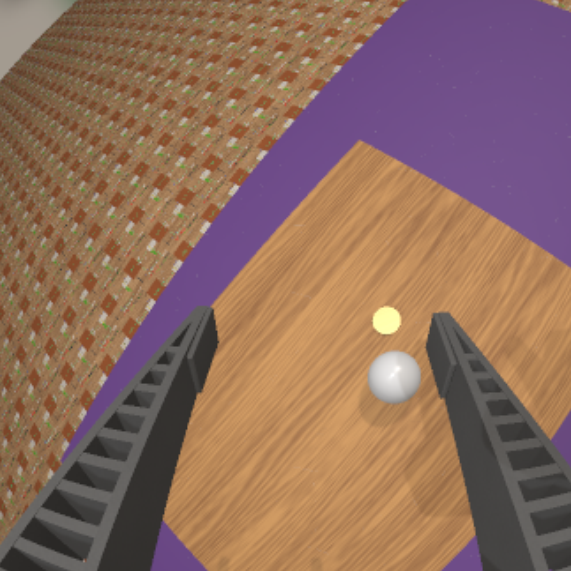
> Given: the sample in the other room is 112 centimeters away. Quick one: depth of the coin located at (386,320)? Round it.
Roughly 33 centimeters from the viewpoint.
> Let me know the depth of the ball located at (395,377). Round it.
It's about 28 centimeters away.
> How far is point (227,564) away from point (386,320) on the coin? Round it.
It comes to 28 centimeters.
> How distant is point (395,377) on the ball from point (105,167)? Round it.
It comes to 172 centimeters.
